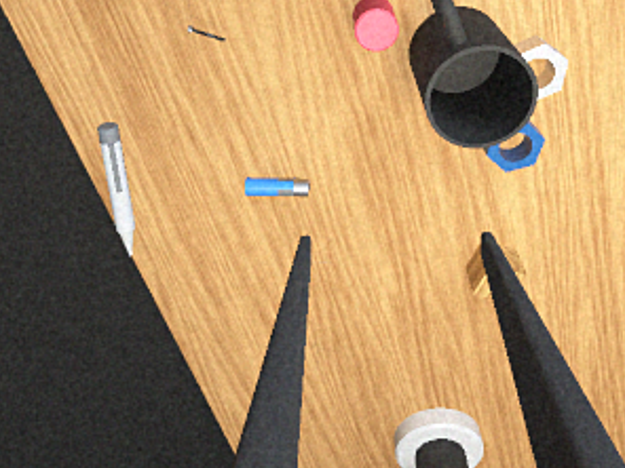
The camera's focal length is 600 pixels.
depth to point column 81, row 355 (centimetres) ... 154.1
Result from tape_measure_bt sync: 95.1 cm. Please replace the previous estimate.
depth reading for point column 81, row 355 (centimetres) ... 95.1
